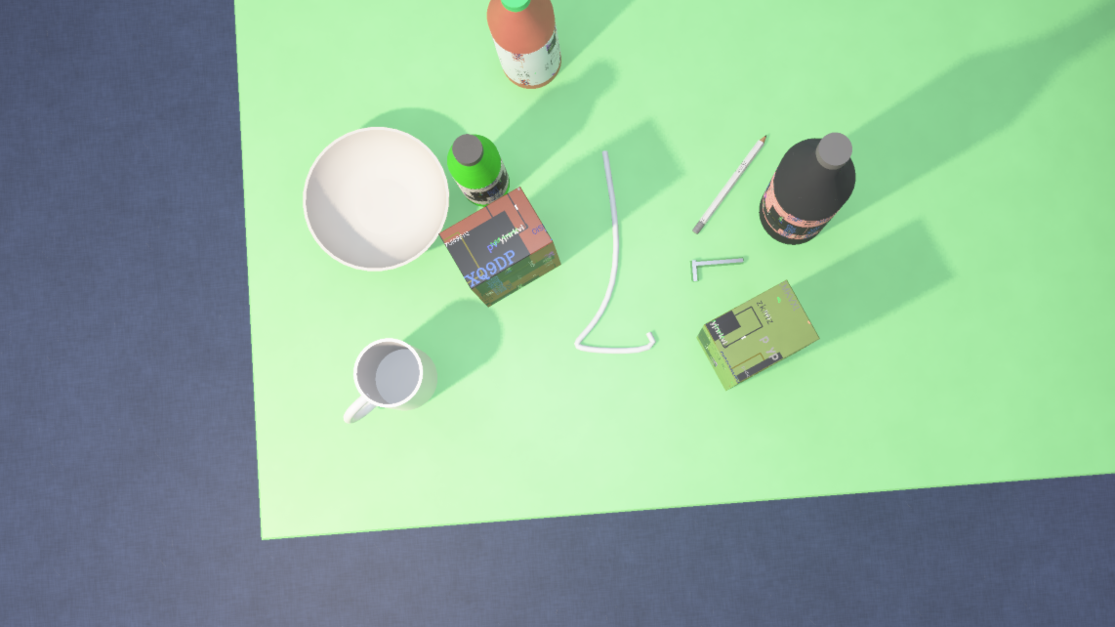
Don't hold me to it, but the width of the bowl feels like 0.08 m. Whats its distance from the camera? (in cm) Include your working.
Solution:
Actual span ≈ 15.7 cm
Edges: (303, 198), (448, 198)
Span in pixels = 448 − 303 = 145 px
Focal length ≈ 1300 px
Distance = focal length × actual span / span in pixels = 1300 × 15.7 / 145 = 140.8 cm
